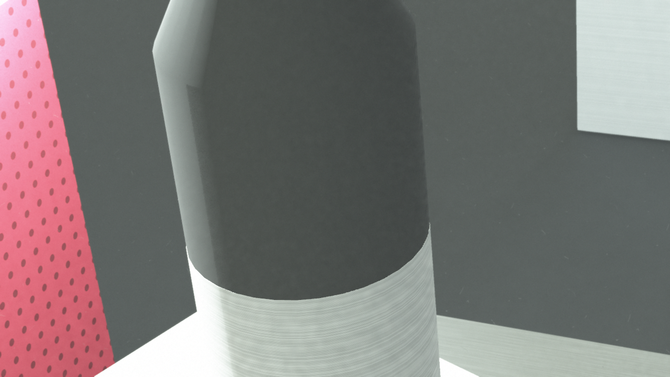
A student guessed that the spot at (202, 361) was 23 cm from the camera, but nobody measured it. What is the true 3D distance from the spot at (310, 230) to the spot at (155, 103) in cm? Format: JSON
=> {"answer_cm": 334.8}
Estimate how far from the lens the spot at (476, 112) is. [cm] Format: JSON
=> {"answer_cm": 355.5}
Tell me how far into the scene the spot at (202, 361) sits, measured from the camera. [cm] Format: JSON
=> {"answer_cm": 71.2}
